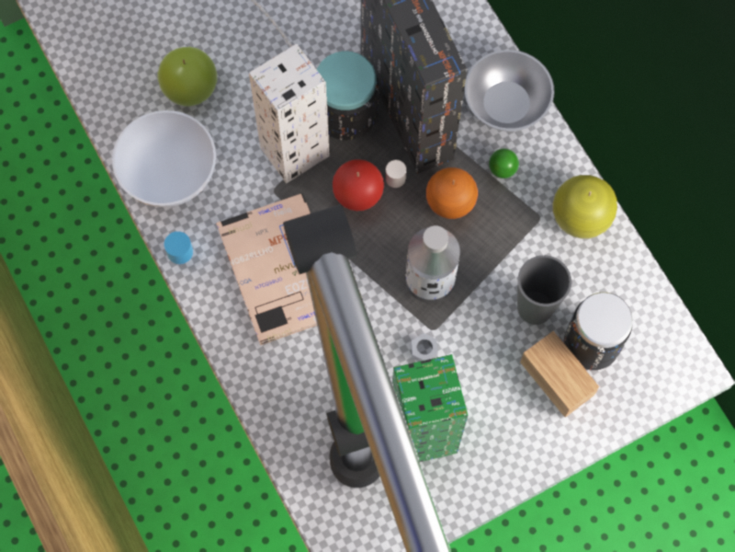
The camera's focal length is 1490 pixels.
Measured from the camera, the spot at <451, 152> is 6.4 feet away.
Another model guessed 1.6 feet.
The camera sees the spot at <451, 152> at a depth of 6.4 feet.
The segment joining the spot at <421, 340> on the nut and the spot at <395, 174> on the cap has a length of 0.7 feet.
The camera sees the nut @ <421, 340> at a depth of 6.2 feet.
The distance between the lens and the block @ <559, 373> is 6 feet.
